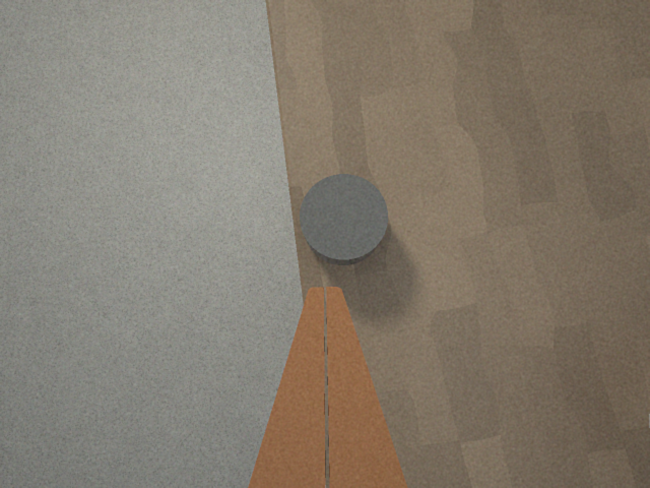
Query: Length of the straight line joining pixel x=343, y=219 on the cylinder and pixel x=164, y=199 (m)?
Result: 1.091 meters
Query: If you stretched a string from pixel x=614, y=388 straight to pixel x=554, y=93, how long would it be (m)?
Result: 0.158 meters
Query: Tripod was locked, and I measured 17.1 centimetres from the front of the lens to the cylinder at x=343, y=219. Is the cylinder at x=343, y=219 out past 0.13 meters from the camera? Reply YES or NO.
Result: YES
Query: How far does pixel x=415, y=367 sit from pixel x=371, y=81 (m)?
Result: 0.154 meters
